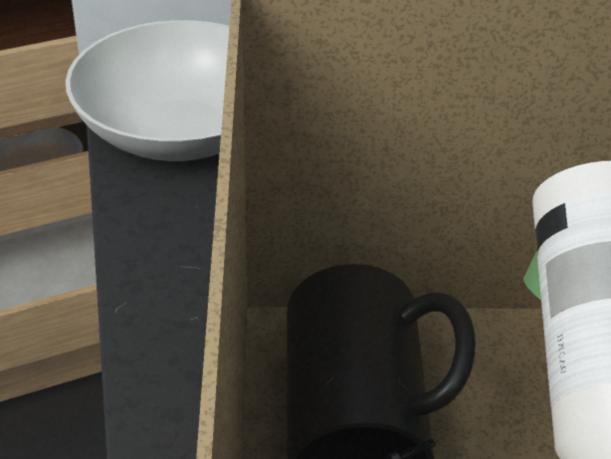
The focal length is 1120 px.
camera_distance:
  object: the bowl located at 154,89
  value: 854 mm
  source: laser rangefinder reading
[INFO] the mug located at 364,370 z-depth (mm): 543
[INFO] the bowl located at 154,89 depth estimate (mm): 854
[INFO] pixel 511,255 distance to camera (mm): 657
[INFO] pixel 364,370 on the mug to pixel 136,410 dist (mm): 149
